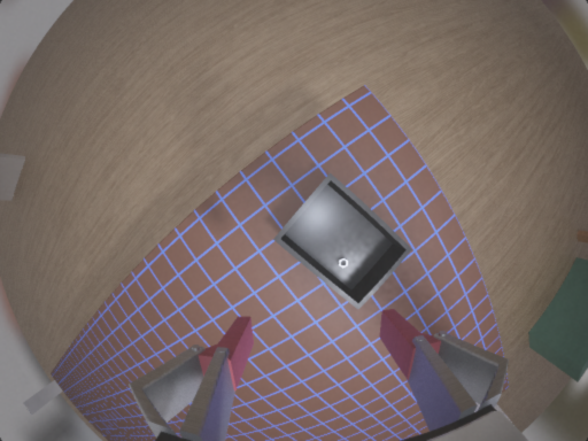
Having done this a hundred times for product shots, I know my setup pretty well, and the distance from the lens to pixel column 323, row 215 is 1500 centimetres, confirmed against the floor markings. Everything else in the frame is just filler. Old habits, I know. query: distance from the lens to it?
I think there's been a mix-up: it looks like 32.5 centimetres, not 1500 centimetres.
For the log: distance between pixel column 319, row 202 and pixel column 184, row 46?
around 129.4 centimetres
